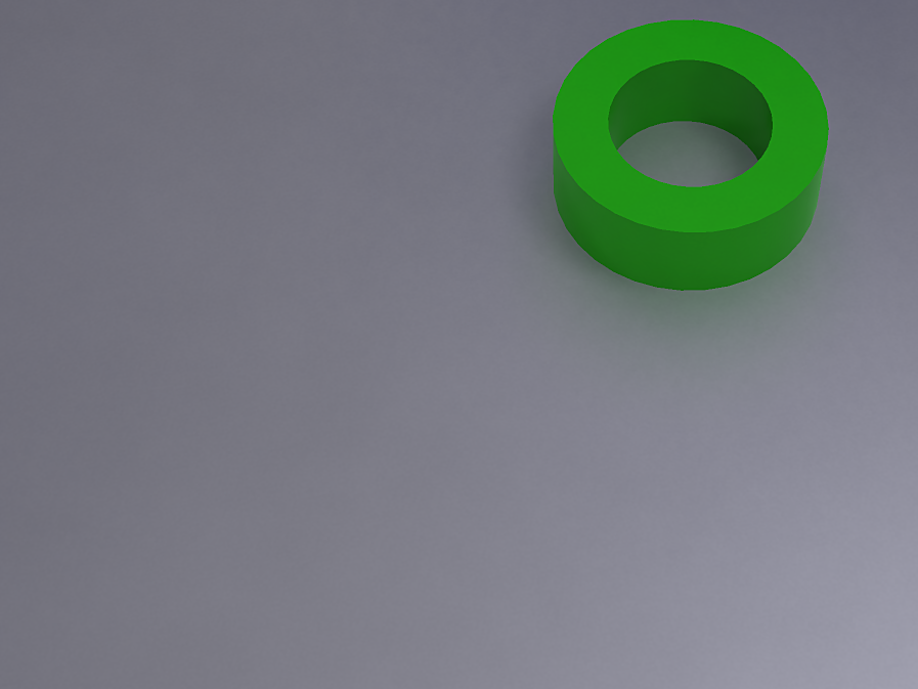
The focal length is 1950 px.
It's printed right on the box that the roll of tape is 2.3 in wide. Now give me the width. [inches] 2.3 in.
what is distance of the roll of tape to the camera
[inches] Approx. 17.5 in.
